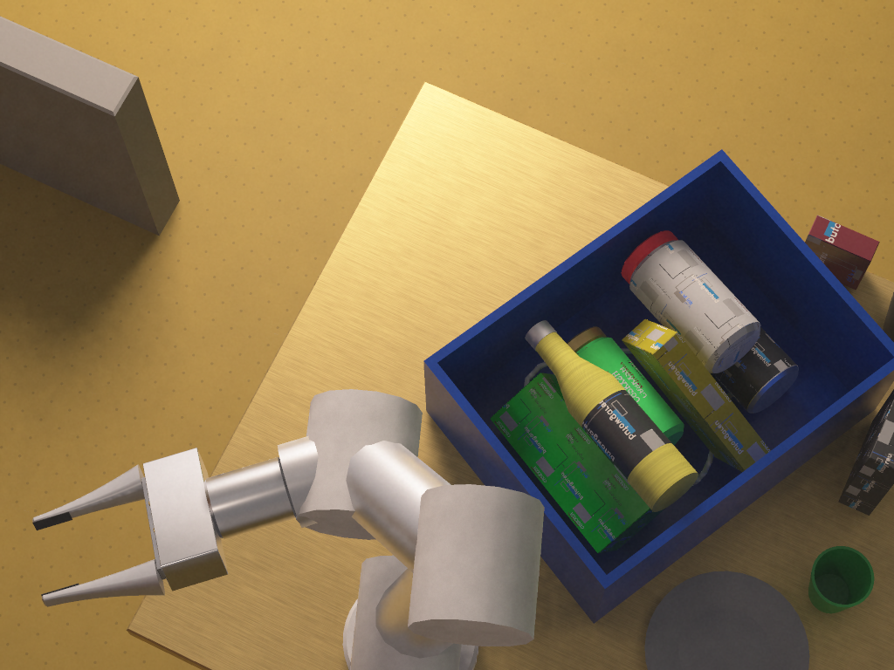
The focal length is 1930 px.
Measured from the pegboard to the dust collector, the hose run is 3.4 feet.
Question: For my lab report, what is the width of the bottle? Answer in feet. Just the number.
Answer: 0.2

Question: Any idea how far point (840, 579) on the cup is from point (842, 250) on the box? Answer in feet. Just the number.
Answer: 1.2

